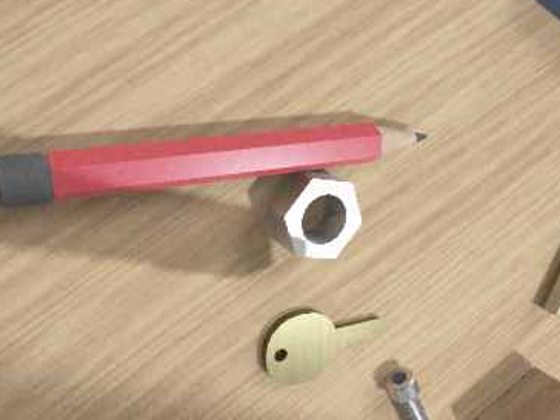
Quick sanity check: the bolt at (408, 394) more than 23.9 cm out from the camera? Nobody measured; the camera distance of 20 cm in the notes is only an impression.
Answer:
No
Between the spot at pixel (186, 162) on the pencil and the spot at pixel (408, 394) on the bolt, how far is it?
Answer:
10.1 cm
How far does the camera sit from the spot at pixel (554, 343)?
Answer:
21.6 cm
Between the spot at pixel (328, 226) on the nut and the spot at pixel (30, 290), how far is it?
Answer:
7.2 cm
